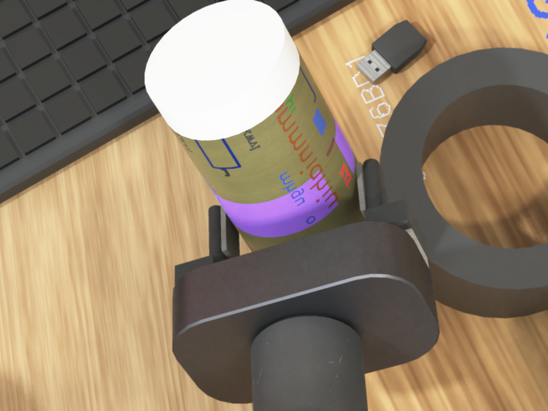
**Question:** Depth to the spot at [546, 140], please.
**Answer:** ~0.725 meters.

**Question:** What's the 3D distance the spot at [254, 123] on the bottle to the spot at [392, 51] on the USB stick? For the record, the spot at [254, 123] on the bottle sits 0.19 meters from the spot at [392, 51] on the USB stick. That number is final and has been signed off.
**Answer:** 0.19 meters.

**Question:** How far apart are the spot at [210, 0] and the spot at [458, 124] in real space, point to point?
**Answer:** ~0.127 meters.

